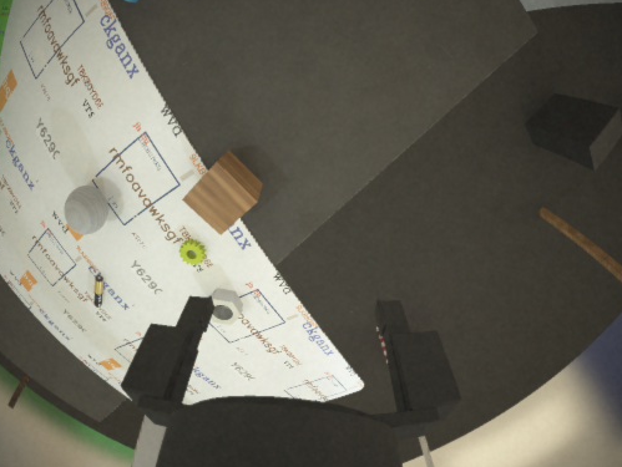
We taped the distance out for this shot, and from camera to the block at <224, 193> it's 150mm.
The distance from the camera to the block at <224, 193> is 150mm.
